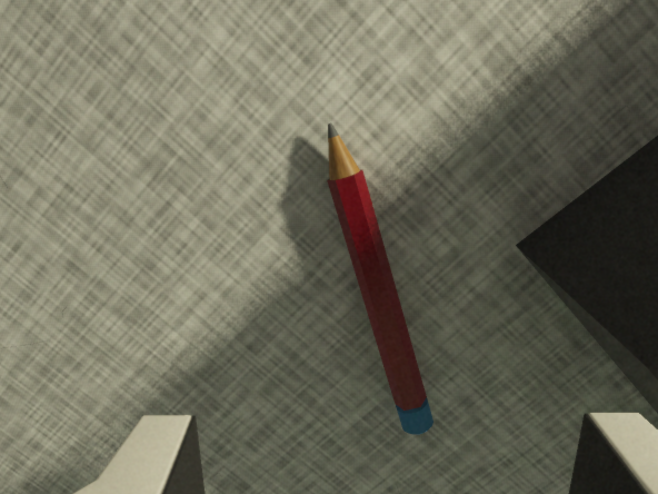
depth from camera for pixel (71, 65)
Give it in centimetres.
13.9
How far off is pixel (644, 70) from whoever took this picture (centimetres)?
13.6
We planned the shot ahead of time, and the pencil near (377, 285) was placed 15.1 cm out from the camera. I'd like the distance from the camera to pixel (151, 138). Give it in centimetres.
15
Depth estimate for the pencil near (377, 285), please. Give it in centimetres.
15.1
